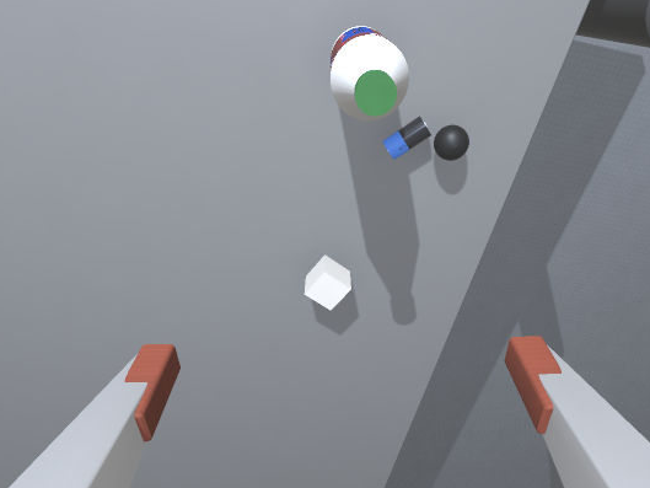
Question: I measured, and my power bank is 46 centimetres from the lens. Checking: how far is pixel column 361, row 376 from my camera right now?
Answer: 71.8 centimetres.

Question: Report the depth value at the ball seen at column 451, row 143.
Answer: 49.2 centimetres.

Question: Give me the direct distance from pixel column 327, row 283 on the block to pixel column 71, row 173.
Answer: 34.2 centimetres.

